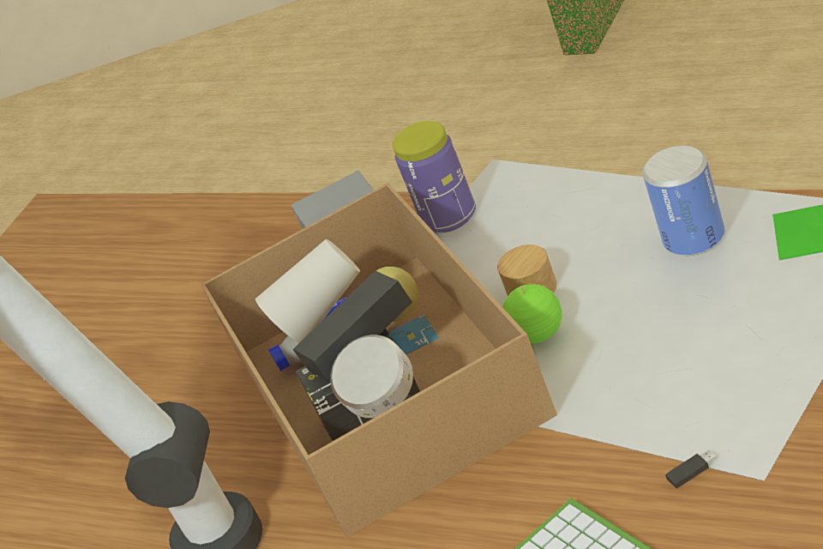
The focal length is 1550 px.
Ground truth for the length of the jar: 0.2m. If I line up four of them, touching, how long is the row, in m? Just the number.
0.8

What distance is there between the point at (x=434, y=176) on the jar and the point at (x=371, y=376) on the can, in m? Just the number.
0.53

